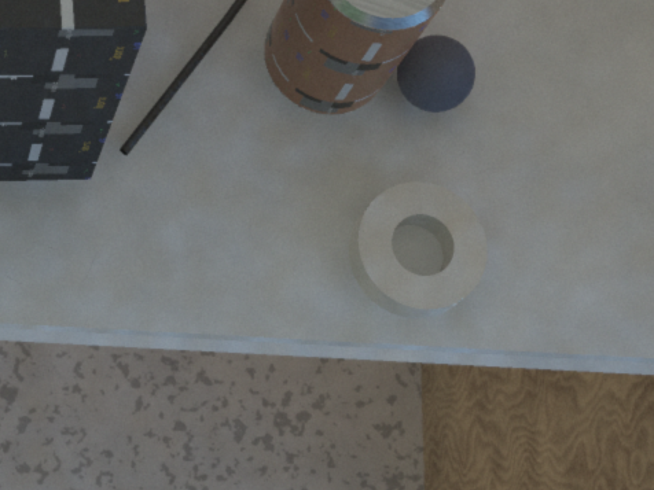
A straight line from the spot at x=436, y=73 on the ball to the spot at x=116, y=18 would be 248 mm long.
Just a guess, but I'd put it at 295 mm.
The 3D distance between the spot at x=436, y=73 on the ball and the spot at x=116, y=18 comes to 248 mm.
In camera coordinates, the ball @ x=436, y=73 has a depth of 943 mm.
